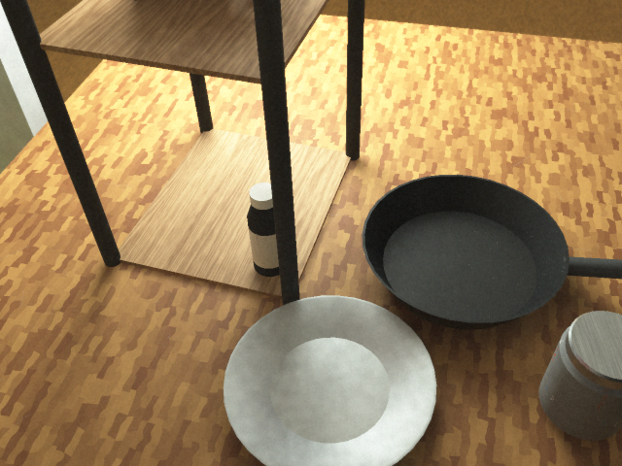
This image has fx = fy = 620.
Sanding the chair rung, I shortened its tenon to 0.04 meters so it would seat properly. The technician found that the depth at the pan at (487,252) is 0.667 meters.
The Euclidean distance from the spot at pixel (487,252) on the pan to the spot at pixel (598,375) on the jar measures 0.228 meters.
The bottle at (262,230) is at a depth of 0.602 meters.
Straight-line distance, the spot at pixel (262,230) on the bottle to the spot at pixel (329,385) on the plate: 0.16 meters.
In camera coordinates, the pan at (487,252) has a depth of 0.667 meters.
